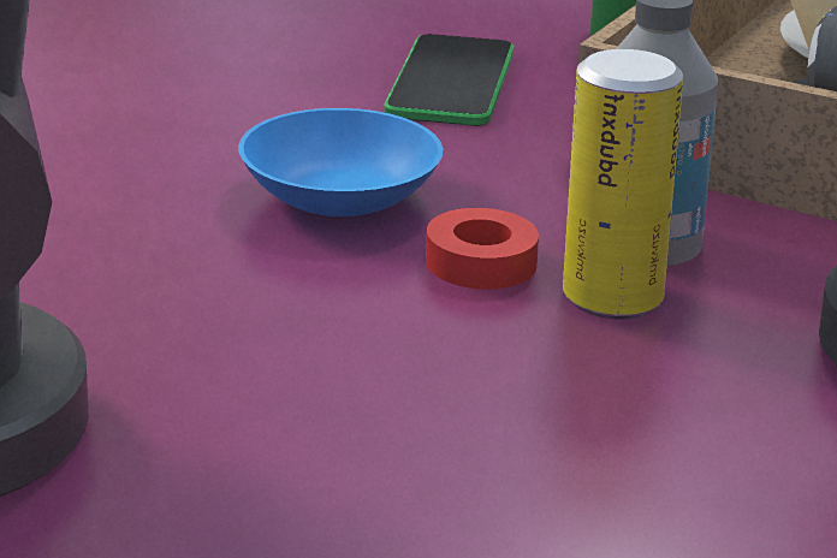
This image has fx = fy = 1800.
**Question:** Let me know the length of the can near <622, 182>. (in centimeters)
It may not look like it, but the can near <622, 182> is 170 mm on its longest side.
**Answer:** It's 17cm.

